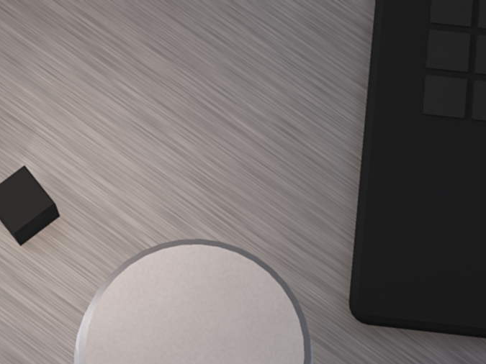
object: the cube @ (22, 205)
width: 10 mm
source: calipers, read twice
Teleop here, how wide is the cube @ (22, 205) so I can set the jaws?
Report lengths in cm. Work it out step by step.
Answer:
Physical size ≈ 1.0 cm (your figure)
So the width is 1.0 cm.
